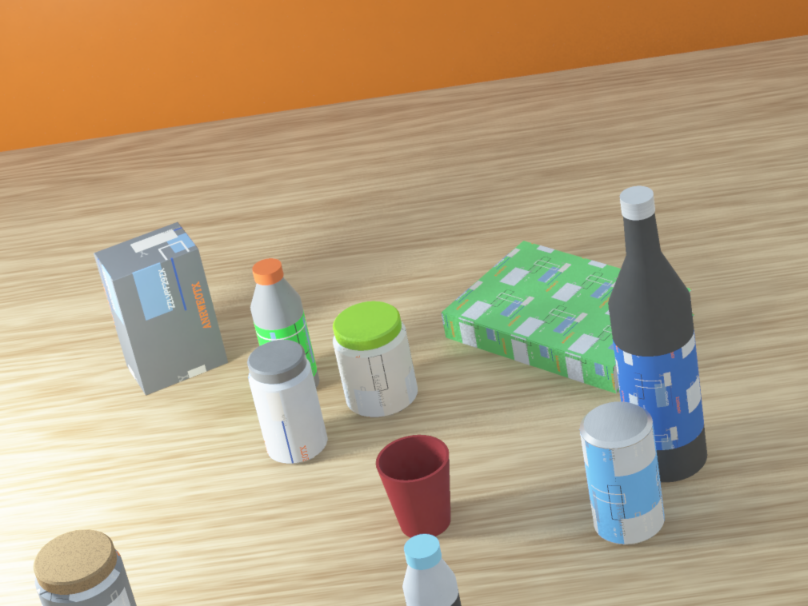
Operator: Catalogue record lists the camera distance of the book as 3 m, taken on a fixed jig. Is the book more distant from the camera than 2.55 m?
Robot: Yep.
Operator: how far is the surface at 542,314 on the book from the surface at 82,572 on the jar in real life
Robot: 0.81 m.
